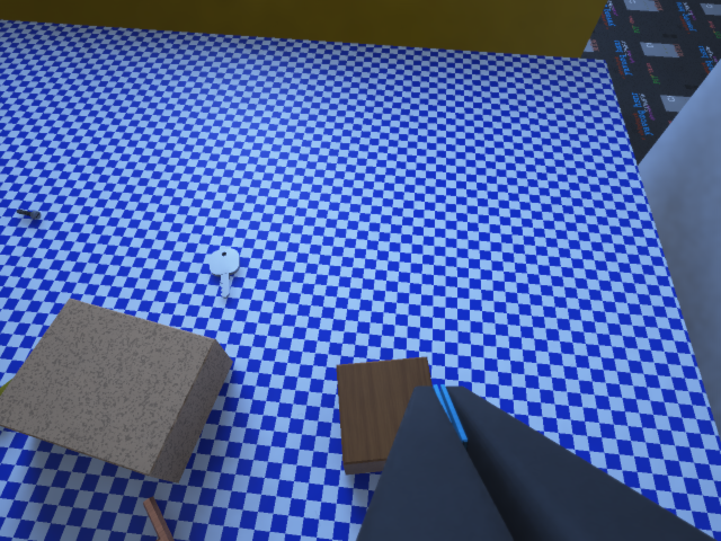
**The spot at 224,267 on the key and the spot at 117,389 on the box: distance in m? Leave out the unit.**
0.119

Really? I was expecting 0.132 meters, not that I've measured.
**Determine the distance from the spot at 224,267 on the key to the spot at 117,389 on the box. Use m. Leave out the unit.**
0.119

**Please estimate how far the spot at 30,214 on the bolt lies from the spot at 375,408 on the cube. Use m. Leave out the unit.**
0.333

